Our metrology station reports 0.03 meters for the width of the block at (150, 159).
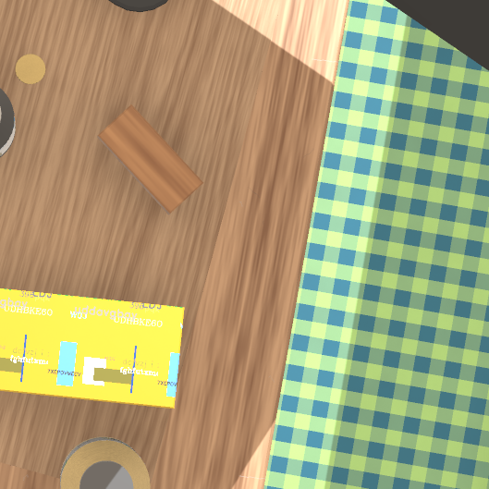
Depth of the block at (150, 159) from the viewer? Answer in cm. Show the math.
True size = 3.0 cm (given)
Edges: (133, 175), (167, 143)
Size in the image = √((167 − 133)² + (175 − 143)²) = 47 px
Focal length ≈ 3330 px
Distance from the camera = focal length × true size / size in the image = 3330 × 3.0 / 47 = 212.6 cm
